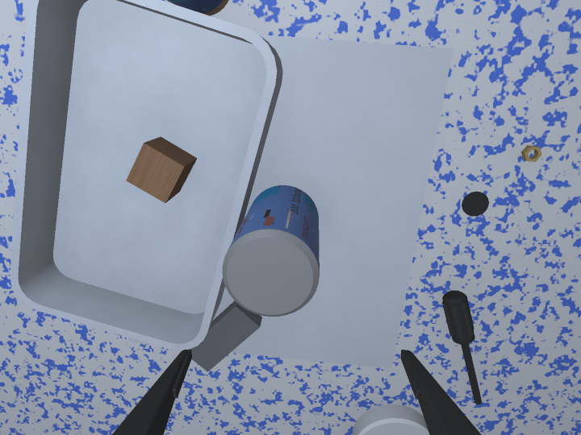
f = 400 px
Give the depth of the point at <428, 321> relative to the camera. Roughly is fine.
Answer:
Maybe 41 cm.
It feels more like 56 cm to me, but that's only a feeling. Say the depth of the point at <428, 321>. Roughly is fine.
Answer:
That's 41 cm.
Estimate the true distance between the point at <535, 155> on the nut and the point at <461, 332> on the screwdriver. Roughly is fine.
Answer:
I get 18 cm.
